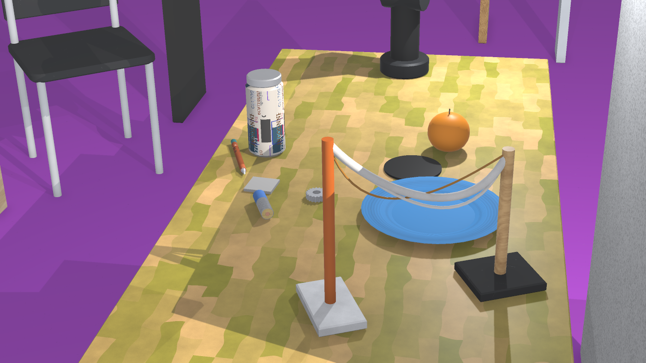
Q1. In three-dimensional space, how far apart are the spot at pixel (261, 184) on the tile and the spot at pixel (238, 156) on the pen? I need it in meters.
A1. Around 0.12 meters.

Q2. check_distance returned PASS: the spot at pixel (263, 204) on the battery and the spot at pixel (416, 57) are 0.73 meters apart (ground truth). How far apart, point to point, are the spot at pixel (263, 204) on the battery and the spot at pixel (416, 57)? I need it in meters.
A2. 0.73 meters.

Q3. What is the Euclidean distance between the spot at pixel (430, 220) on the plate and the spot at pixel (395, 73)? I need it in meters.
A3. Around 0.66 meters.

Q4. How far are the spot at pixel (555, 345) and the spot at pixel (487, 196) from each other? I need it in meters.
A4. Around 0.41 meters.

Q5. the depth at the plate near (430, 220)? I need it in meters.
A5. Around 1.61 meters.

